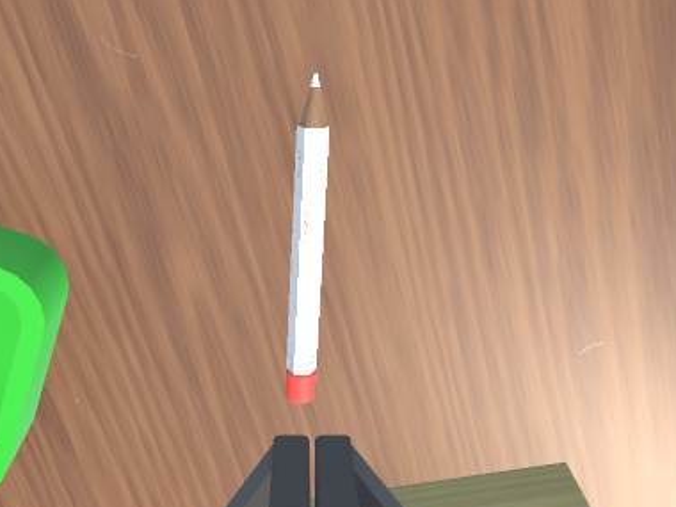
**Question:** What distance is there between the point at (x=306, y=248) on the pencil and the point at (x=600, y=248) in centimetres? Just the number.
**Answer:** 10.2

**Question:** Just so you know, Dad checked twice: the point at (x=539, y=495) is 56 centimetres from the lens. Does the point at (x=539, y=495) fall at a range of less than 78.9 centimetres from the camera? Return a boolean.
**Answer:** true

